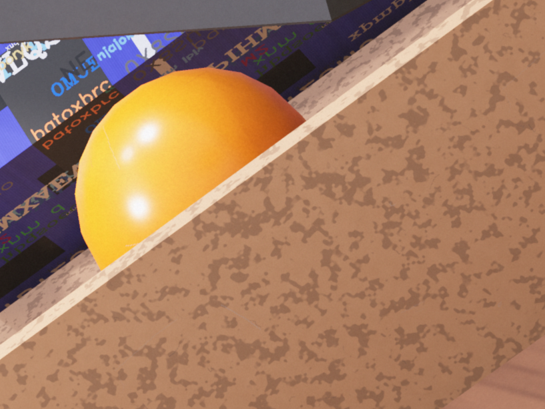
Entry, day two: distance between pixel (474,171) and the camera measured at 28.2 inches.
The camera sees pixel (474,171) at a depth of 28.2 inches.
